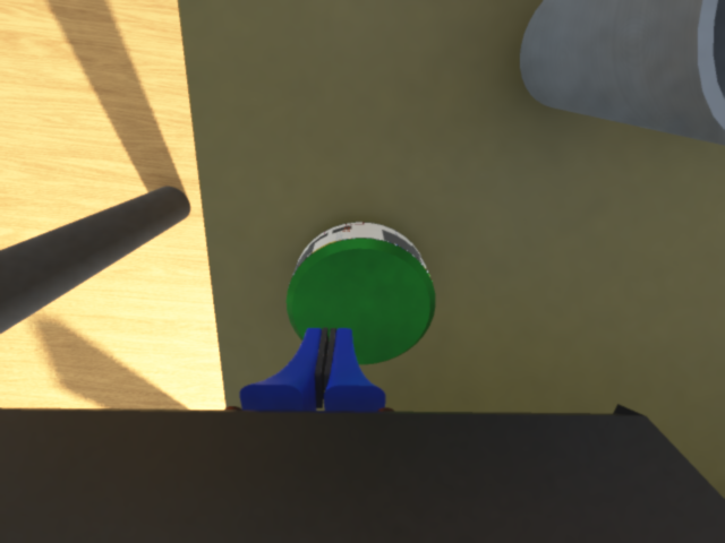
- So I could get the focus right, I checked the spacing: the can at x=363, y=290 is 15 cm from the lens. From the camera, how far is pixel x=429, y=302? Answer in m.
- Roughly 0.154 m.
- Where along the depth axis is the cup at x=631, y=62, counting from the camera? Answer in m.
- Roughly 0.075 m.
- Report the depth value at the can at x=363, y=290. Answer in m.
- 0.15 m.
